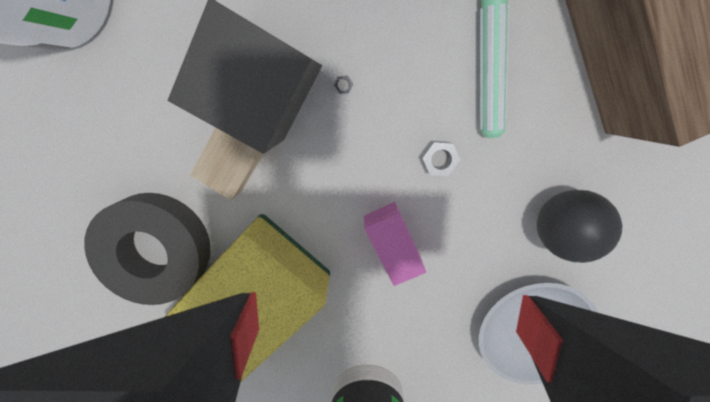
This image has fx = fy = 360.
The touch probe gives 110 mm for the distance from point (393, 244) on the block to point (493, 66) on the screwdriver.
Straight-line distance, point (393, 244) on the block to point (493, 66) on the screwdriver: 110 mm.
